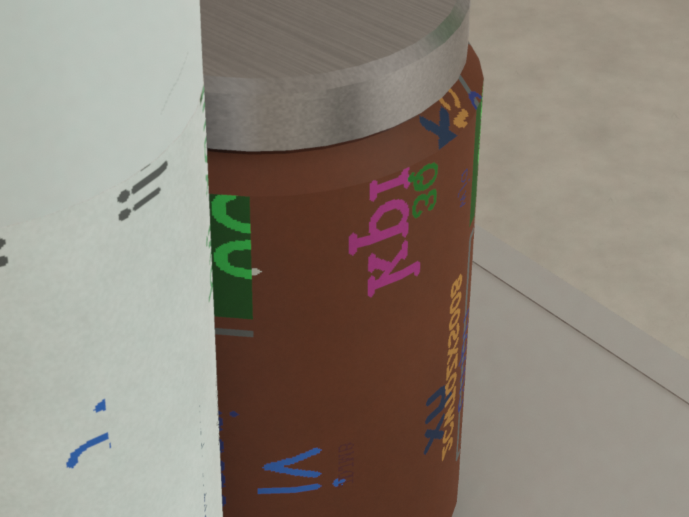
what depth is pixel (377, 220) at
315 mm.
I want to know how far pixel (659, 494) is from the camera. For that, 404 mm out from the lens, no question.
404 mm.
